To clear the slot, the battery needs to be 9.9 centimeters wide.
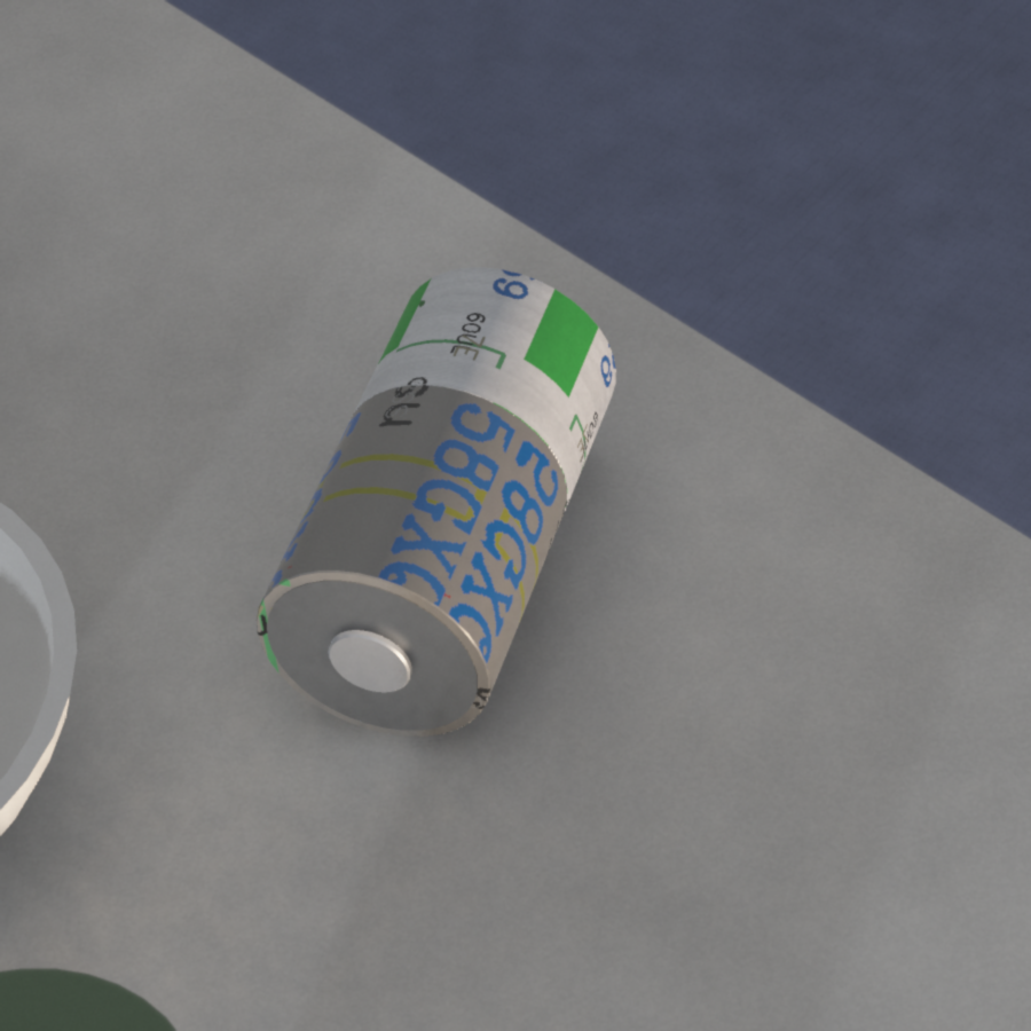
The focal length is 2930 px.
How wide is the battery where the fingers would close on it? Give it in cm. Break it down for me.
Depth ≈ 40.2 cm
Opposite edges: (336, 449), (546, 552)
Apparent size = sqrt((546 - 336)^2 + (552 - 449)^2) = 234 px
Real size = depth * apparent size / focal length = 40.2 * 234 / 2930 = 3.2 cm
